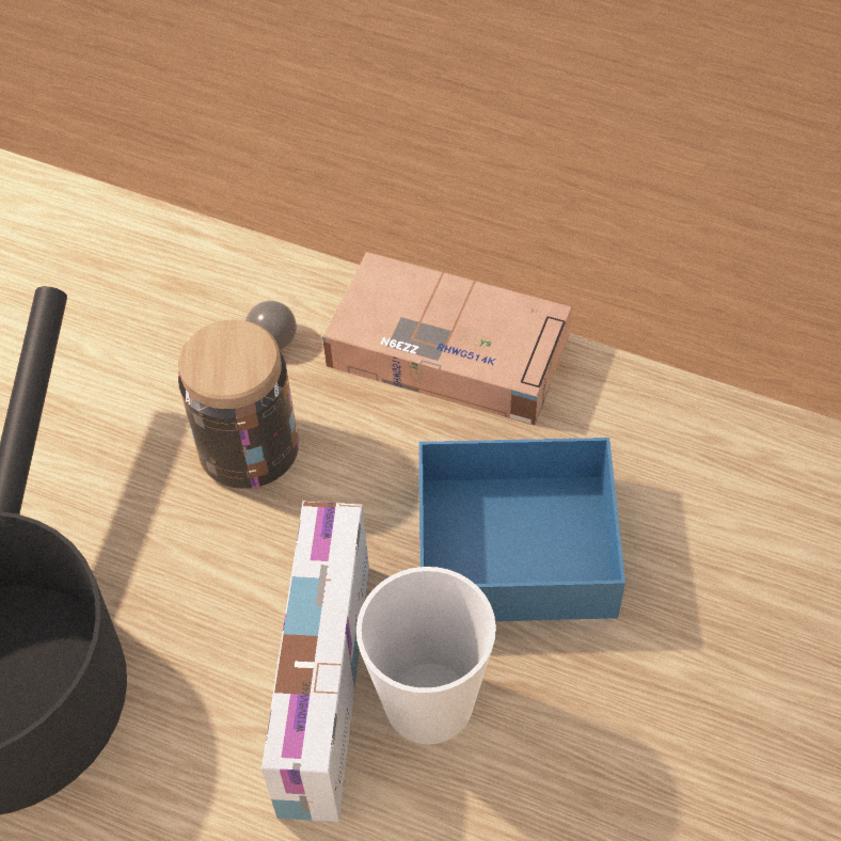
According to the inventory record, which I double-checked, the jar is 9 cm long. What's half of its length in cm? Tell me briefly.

That comes to 4.5 cm.

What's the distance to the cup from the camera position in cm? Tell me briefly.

66 cm from the camera.

